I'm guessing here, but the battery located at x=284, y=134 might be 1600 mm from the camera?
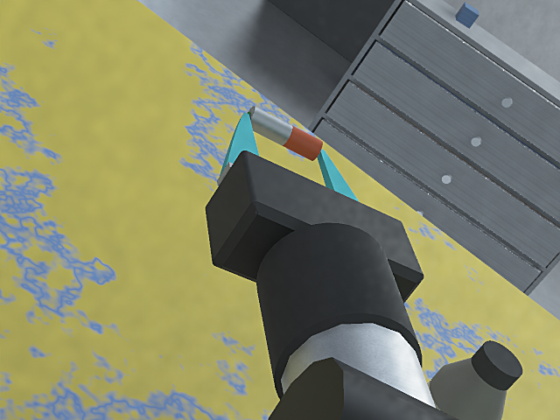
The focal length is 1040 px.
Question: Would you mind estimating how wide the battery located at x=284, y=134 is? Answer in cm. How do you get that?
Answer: Depth ≈ 64.1 cm
Edge pixels: (278, 143), (288, 123)
Size in the image = √((288 − 278)² + (143 − 123)²) = 22 px
Physical size = depth × size in the image / focal length = 64.1 × 22 / 1040 = 1.4 cm
